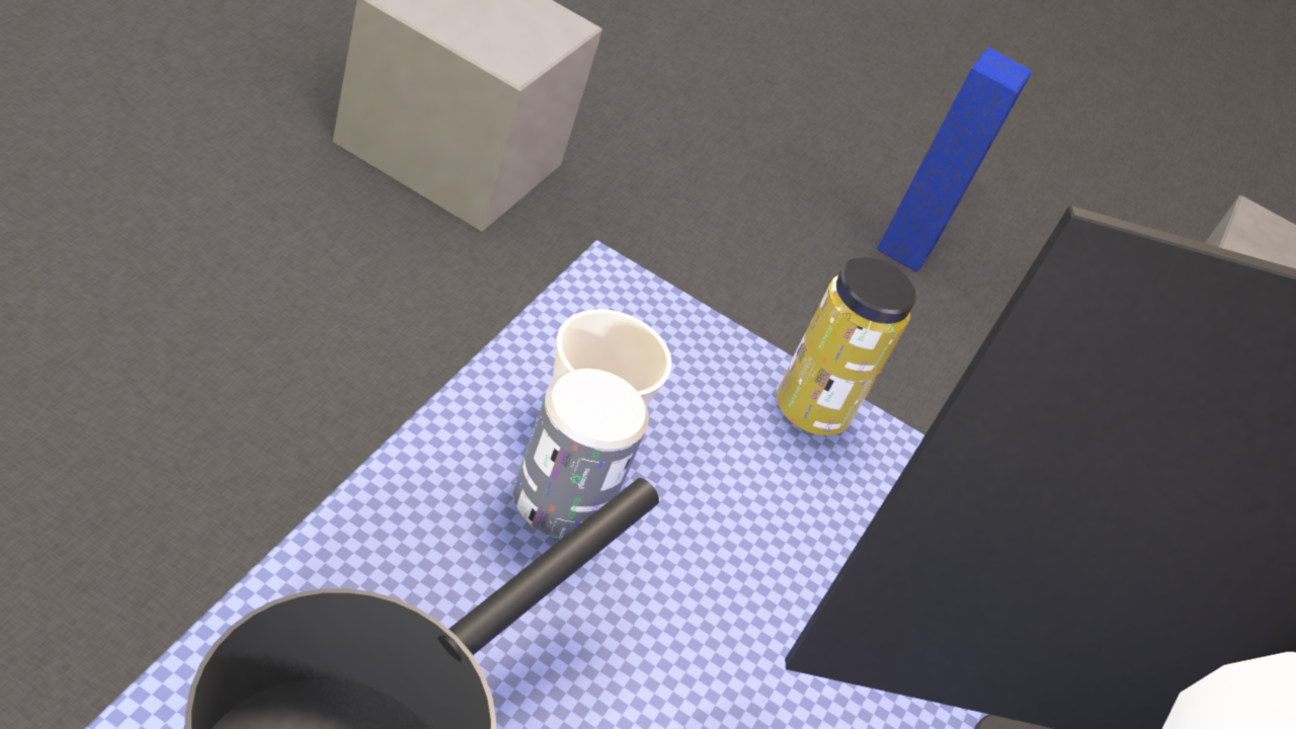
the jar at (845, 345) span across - 65 millimetres.
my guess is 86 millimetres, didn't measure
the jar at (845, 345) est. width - 65 millimetres.
